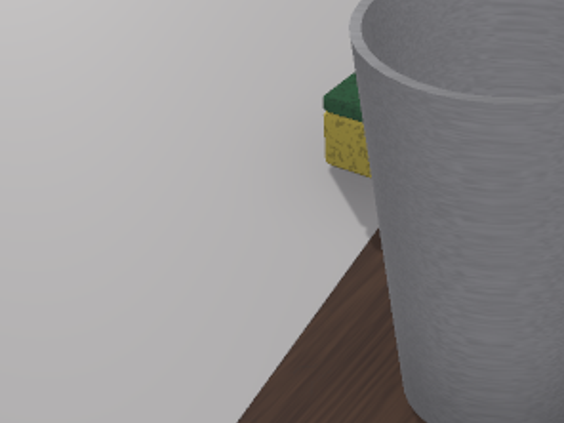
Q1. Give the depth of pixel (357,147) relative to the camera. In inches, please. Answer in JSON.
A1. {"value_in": 21.3}

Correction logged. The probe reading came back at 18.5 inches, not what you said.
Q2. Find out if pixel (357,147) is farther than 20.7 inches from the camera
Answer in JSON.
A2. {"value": false}

